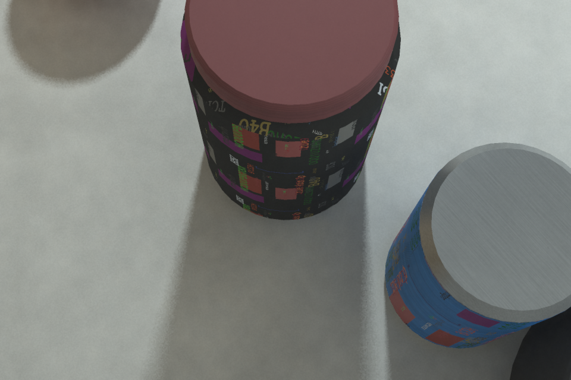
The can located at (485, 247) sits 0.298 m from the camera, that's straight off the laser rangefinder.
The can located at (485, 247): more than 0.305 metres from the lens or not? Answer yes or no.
no
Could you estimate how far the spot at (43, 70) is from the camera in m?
0.432
